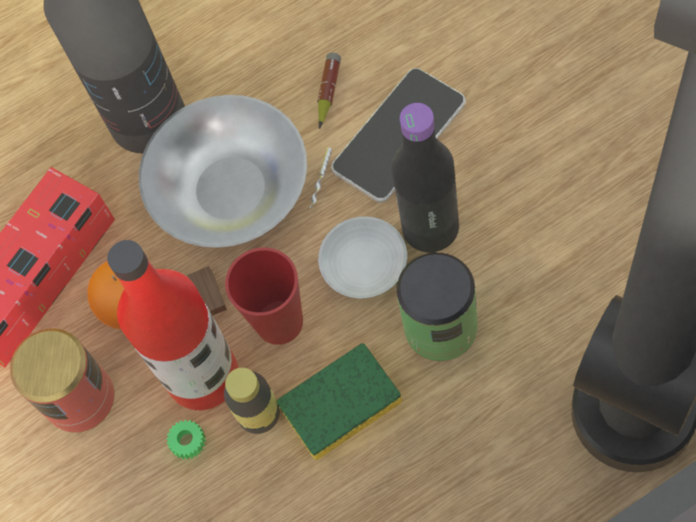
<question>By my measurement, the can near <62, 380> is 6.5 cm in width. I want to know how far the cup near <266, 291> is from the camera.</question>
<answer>124.8 cm</answer>
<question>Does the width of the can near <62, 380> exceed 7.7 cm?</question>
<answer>No</answer>
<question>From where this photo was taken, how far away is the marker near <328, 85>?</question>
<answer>134.3 cm</answer>
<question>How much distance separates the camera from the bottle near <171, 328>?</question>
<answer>107.2 cm</answer>
